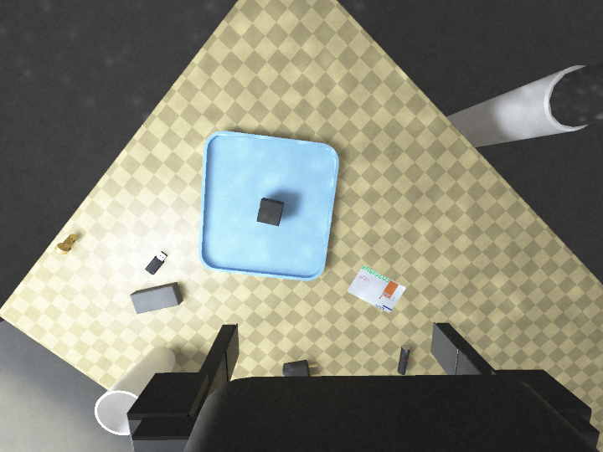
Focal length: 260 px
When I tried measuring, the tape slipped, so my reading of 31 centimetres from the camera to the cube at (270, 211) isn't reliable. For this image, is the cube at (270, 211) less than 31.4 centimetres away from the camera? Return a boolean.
False
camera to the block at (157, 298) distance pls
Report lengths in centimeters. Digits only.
42.8
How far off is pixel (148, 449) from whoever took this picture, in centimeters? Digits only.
6.2
